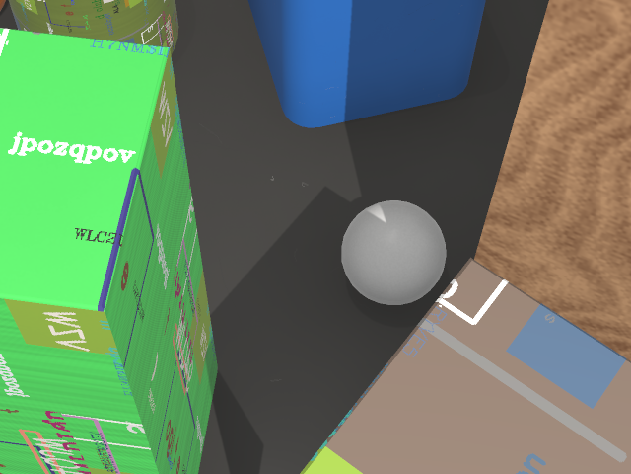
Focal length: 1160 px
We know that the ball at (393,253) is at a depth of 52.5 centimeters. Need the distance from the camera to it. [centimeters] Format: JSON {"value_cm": 52.5}
